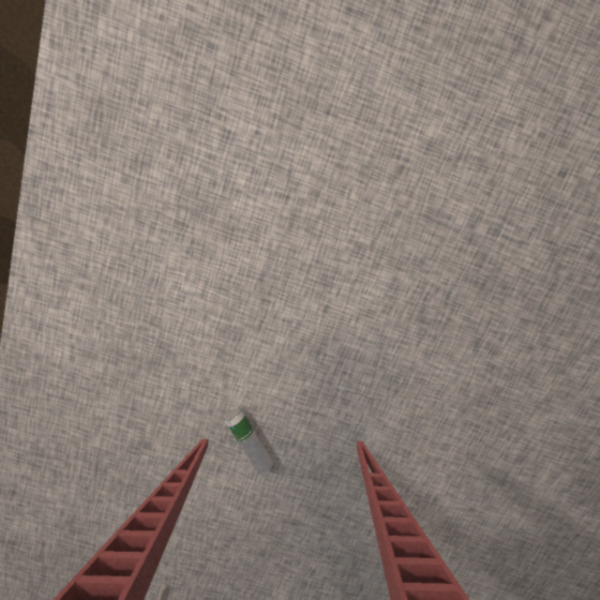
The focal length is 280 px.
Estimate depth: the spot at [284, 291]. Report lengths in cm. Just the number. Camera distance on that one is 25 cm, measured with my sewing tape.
25

